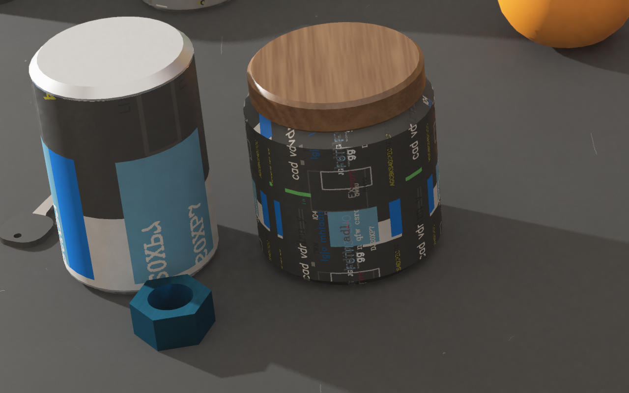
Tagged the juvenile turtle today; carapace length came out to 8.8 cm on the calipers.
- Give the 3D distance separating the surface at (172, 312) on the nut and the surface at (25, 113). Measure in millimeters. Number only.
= 241
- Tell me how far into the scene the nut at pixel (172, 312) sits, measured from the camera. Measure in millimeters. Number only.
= 882
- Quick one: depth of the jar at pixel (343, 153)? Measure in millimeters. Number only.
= 874
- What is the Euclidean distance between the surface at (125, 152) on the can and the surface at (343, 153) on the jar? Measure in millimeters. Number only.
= 96
